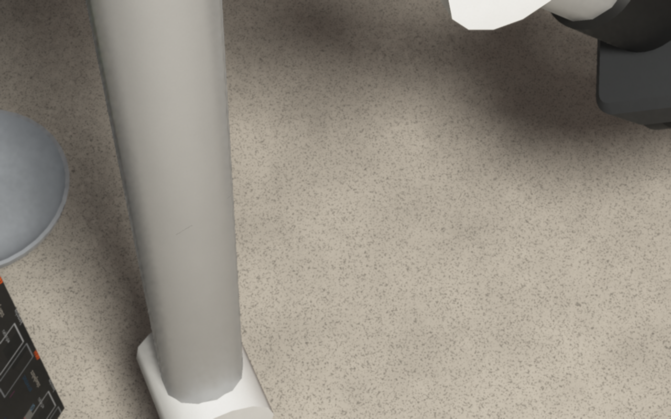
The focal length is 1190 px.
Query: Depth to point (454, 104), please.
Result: 931 millimeters
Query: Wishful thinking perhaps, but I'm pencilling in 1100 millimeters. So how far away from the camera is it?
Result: 931 millimeters
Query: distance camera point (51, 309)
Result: 834 millimeters
